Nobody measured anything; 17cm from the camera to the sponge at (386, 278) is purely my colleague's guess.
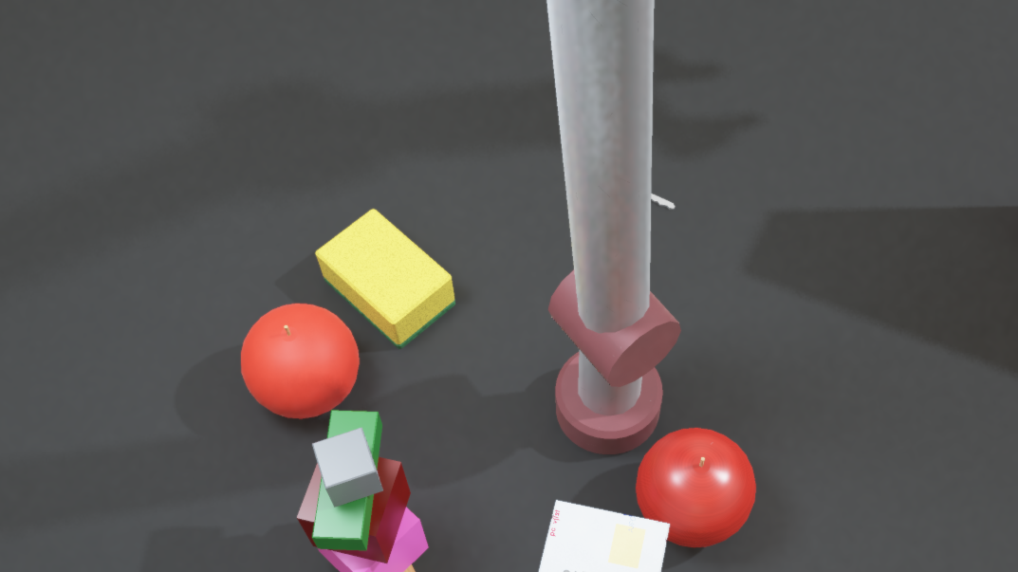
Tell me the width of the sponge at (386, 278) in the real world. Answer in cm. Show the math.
Depth ≈ 86.4 cm
Edges: (356, 310), (416, 245)
Apparent size = √((416 - 356)² + (310 - 245)²) = 88 px
Focal length ≈ 1130 px
Physical size = depth · apparent size / focal length = 86.4 · 88 / 1130 = 6.7 cm
